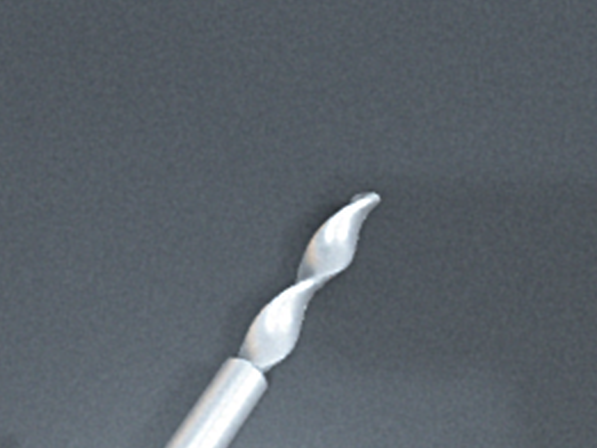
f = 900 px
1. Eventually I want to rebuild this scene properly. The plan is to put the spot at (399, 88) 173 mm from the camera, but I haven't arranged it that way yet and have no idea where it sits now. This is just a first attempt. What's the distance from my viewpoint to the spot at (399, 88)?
222 mm.
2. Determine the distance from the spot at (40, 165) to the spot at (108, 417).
approx 61 mm
